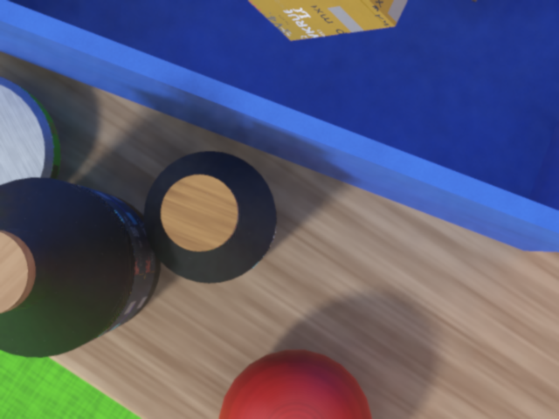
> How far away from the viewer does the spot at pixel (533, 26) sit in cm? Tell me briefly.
Looks like 83.4 centimeters.
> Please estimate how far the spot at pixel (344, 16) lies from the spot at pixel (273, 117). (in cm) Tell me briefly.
Estimated: 5 centimeters.
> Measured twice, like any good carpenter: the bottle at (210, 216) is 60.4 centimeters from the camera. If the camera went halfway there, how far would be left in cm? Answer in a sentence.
That comes to 30.2 centimeters.
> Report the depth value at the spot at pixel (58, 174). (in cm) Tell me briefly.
83.6 centimeters.
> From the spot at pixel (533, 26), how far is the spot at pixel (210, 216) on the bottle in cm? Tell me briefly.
Straight line: 30.1 centimeters.
